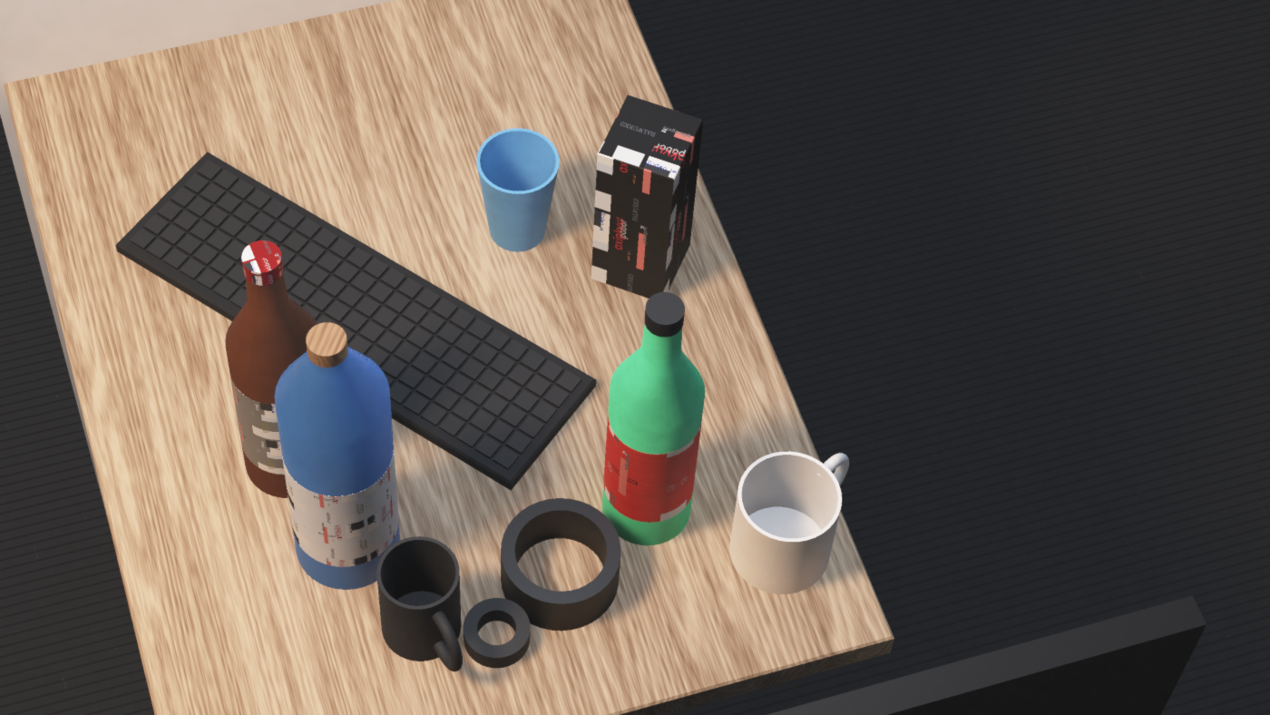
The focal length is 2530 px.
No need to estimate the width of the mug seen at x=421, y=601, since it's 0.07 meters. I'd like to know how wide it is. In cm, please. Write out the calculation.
Actual size: about 7.0 cm (given)
So the width is 7.0 cm.
